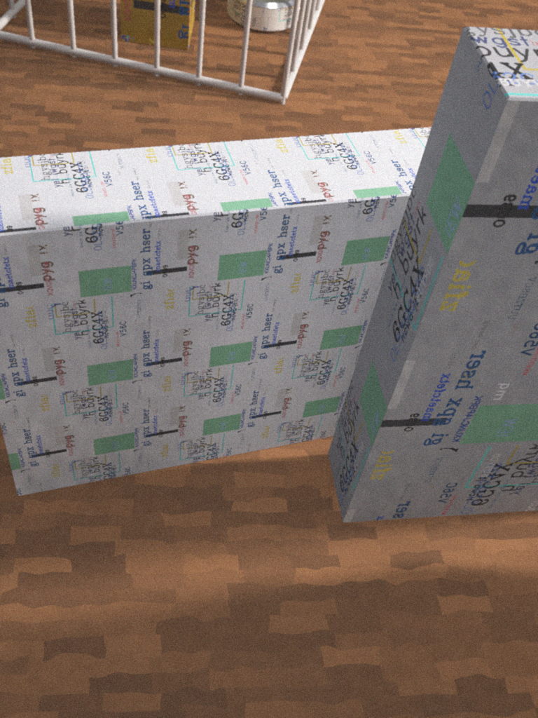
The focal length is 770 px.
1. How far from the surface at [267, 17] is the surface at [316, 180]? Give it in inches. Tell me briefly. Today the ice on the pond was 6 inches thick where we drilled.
roughly 23.2 inches
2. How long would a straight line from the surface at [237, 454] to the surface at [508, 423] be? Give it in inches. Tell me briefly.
Looks like 6.9 inches.
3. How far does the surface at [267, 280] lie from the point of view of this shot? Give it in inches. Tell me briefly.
Approximately 15.3 inches.
